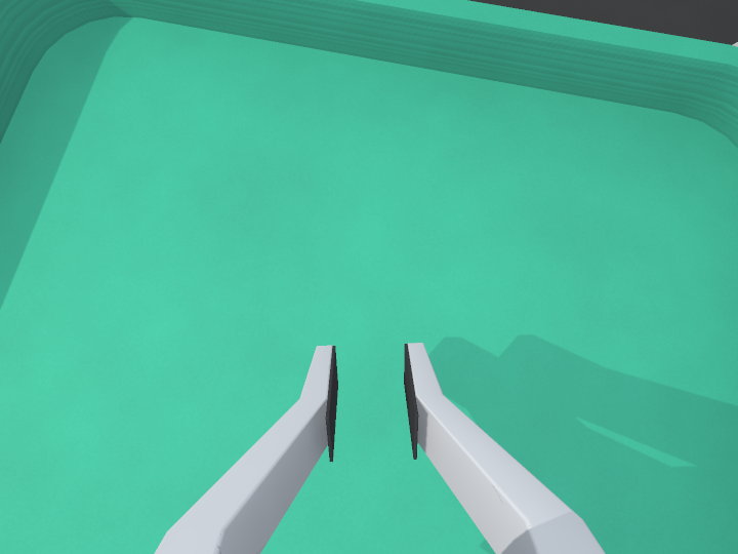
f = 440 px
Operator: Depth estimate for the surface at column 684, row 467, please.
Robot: 13.2 cm
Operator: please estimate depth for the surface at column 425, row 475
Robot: 13.2 cm
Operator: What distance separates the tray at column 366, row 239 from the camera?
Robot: 14.9 cm
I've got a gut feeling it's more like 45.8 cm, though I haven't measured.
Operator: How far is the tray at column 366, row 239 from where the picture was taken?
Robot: 14.9 cm
